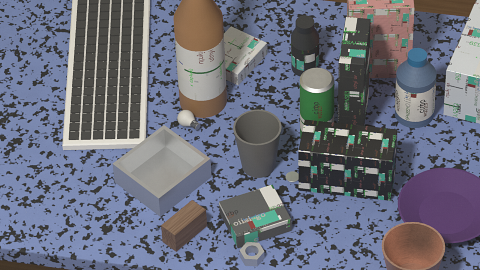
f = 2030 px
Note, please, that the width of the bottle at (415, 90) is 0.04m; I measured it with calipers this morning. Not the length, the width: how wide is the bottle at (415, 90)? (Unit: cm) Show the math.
Physical size ≈ 4.0 cm, as given
Answer: 4.0 cm
